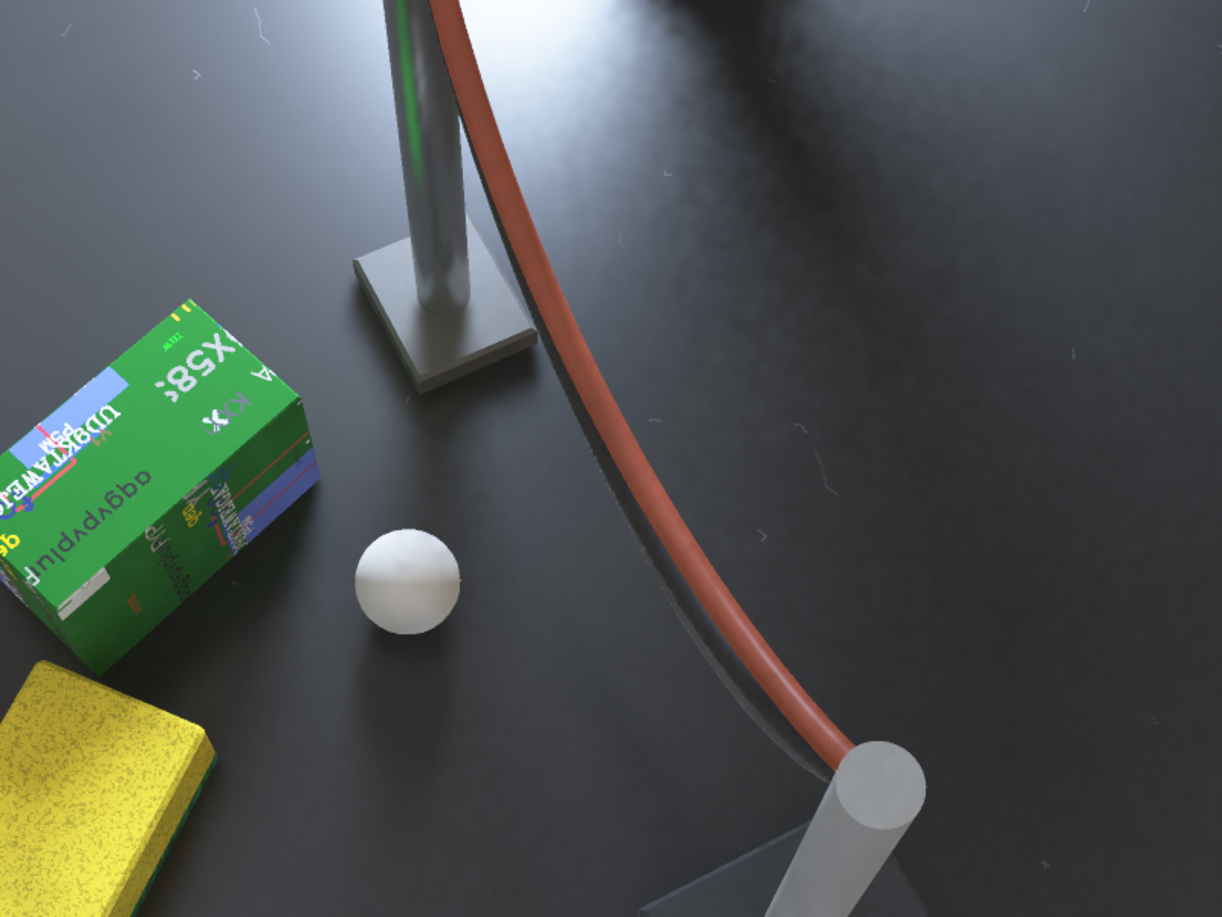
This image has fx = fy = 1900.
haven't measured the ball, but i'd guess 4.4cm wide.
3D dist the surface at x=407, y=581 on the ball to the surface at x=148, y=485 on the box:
10.7cm
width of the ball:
4.1cm
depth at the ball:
75.8cm
